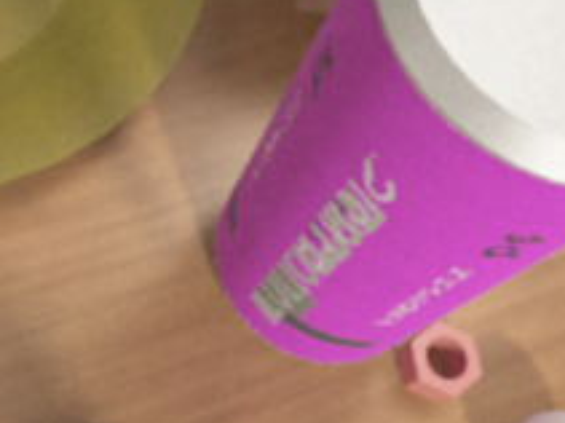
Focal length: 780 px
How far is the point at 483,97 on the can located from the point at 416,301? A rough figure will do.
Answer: 6 cm
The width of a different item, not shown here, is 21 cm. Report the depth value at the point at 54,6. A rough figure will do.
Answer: 24 cm
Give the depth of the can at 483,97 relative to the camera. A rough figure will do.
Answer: 12 cm
